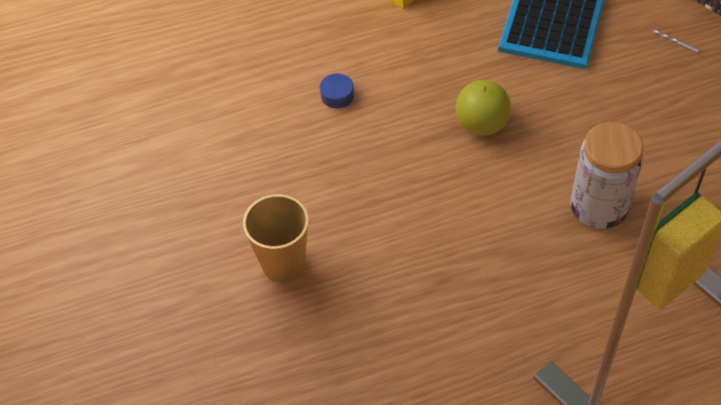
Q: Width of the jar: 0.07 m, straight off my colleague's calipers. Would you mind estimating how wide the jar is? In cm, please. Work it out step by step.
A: Real span = 7.0 cm (from the question)
No estimate is needed, so the answer is 7.0 cm.
